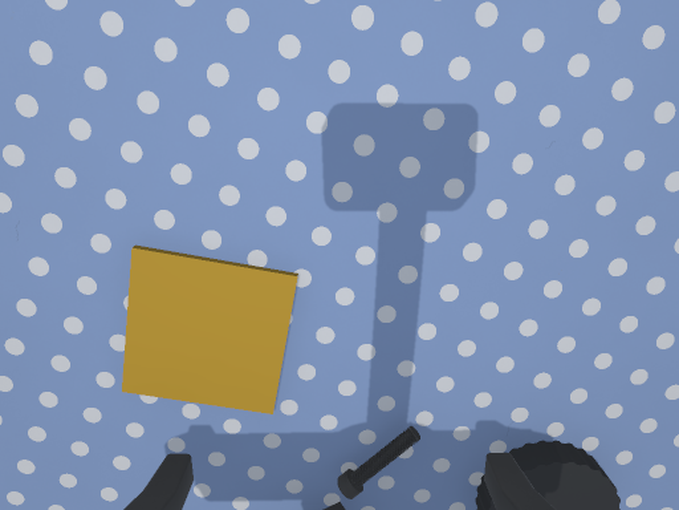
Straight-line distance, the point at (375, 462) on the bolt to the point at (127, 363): 96 mm.
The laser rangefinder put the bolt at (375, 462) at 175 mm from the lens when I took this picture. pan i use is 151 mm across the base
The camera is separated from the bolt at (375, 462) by 175 mm.
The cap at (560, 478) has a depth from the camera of 173 mm.
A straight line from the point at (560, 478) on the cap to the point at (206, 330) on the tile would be 138 mm long.
